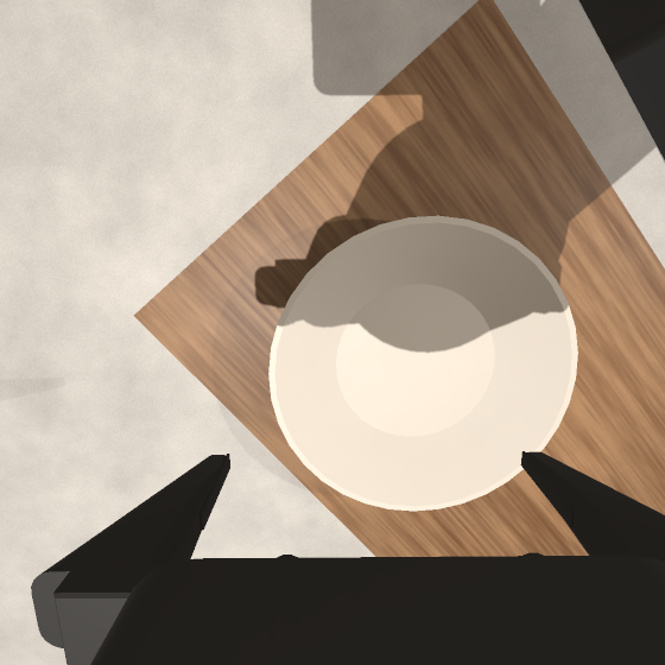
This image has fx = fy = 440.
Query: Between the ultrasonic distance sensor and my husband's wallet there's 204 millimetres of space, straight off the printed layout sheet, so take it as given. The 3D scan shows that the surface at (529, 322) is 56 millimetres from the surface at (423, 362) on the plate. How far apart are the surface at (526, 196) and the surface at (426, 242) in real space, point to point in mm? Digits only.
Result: 60
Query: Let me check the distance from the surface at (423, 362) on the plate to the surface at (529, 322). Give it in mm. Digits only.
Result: 56
